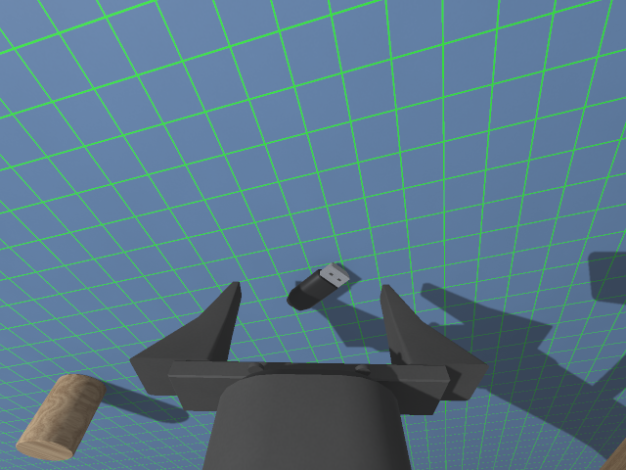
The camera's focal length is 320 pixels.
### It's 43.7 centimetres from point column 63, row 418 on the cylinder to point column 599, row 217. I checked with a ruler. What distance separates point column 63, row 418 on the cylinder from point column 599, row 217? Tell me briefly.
43.7 centimetres

